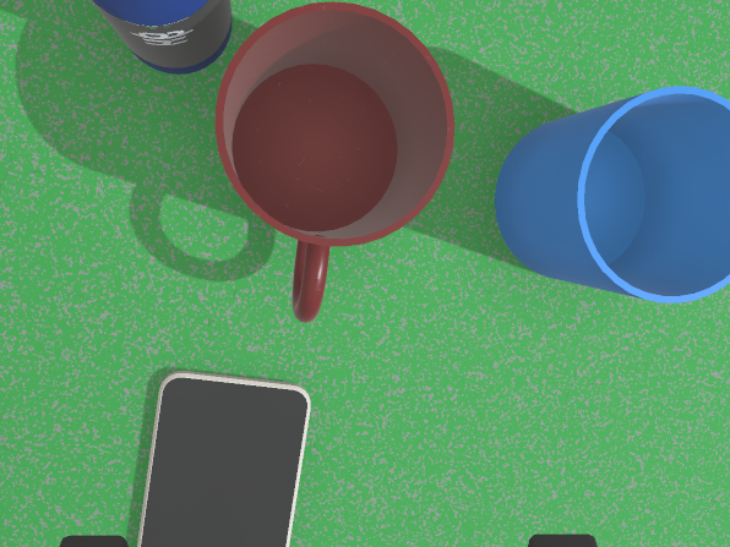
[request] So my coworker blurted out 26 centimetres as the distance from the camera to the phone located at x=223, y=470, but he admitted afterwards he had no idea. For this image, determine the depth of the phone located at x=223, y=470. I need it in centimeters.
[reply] 33.8 cm.
